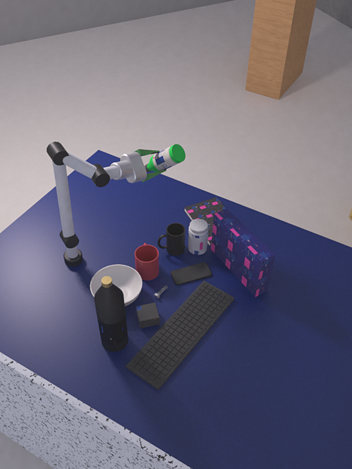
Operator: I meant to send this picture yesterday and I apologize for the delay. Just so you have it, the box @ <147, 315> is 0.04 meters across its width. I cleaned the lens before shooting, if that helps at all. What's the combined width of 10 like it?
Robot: 0.4 meters
